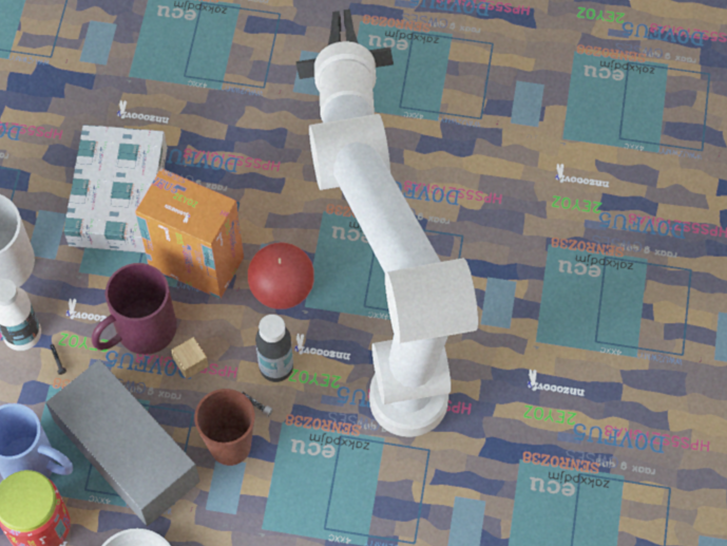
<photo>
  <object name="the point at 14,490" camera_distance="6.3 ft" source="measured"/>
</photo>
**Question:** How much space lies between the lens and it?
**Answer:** The camera is 6.3 ft from the point at 14,490.

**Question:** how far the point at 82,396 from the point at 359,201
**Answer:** It comes to 1.4 ft.

